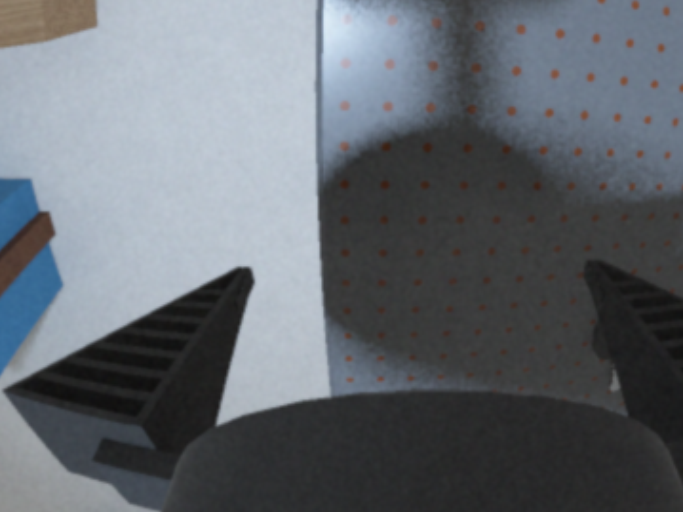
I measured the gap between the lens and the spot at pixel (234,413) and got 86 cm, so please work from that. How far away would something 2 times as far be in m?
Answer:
That comes to 1.72 metres.
